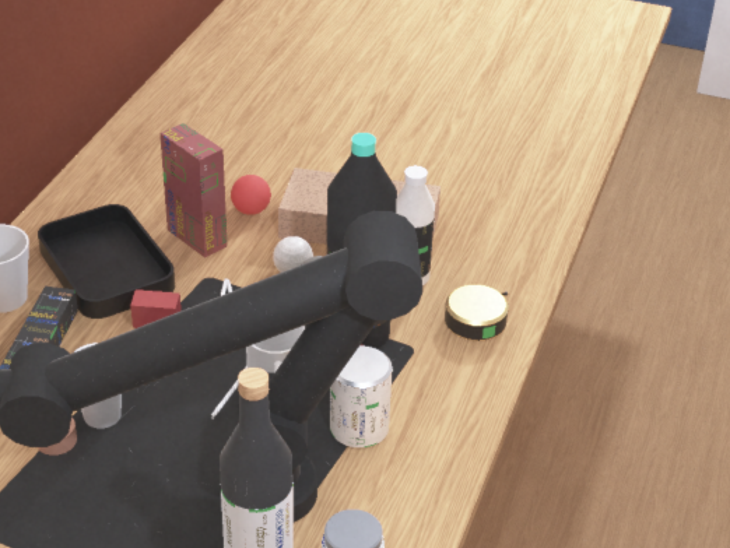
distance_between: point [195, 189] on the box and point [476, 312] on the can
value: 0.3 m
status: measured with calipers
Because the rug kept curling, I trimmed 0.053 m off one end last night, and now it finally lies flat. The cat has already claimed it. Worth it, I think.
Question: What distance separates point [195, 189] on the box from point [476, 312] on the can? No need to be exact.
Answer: 0.3 m.

